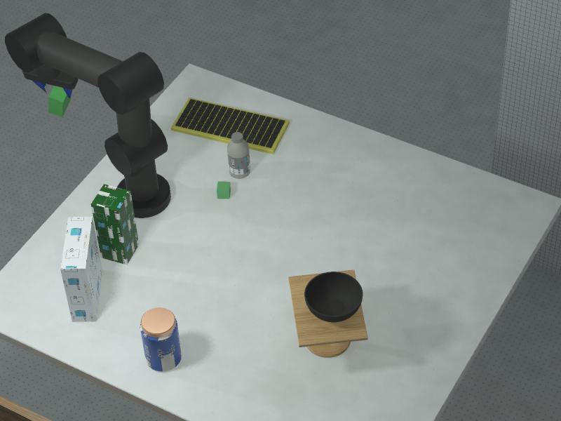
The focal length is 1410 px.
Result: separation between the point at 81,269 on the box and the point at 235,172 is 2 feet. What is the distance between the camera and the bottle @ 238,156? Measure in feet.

The camera is 12 feet from the bottle @ 238,156.

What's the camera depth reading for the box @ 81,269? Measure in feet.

That's 10.7 feet.

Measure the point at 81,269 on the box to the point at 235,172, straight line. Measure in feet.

I get 2 feet.

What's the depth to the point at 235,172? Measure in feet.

Depth: 12.2 feet.

